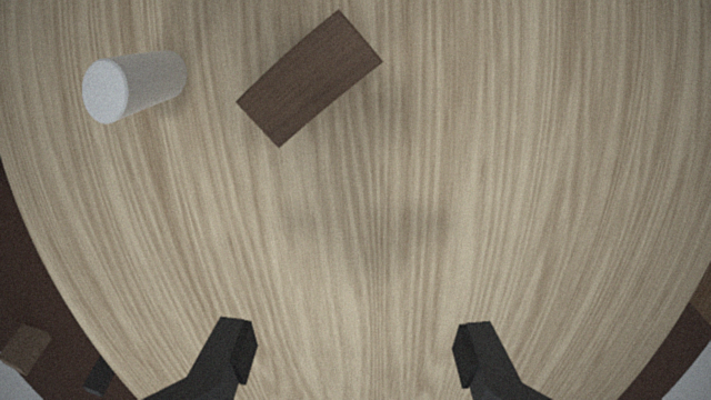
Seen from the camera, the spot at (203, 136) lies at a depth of 22.8 cm.
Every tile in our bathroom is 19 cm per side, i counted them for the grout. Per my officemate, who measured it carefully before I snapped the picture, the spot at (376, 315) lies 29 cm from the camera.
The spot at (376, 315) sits 29 cm from the camera.
